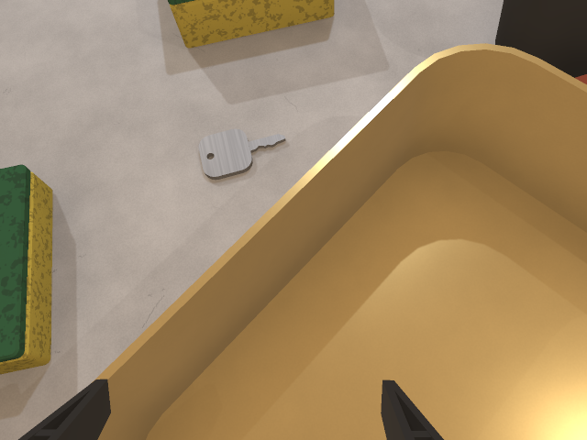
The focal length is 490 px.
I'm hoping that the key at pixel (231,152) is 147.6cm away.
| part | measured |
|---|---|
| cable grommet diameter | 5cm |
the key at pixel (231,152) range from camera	26cm.
